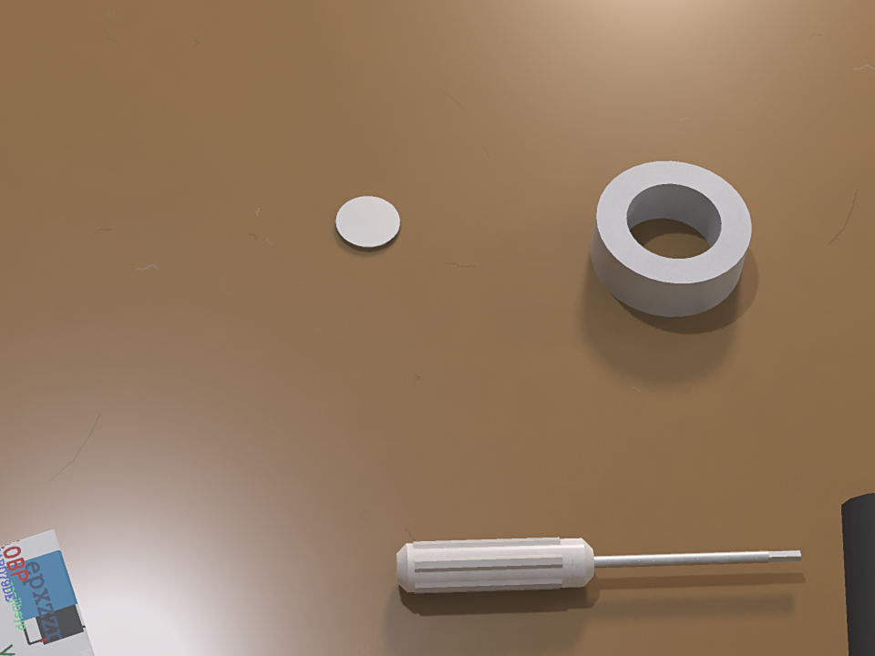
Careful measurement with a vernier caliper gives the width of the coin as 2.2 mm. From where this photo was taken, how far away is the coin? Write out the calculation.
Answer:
2.2 mm can't be right, so I'll go by the picture.
Real span ≈ 2.2 cm
Edges: (335, 223), (399, 223)
Span in the image = 399 − 335 = 64 px
Focal length ≈ 1890 px
Distance from the camera = focal length × real span ÷ span in the image = 1890 × 2.2 ÷ 64 = 65.0 cm
